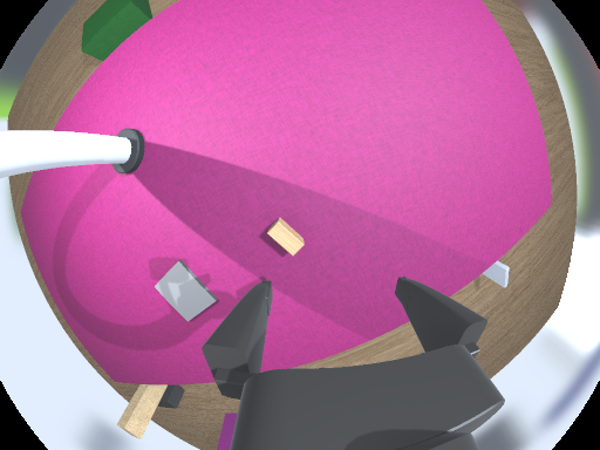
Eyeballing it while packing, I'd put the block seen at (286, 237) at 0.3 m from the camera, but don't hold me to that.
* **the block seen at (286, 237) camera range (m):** 0.31
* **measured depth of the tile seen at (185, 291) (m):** 0.36
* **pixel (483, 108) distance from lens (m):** 0.29
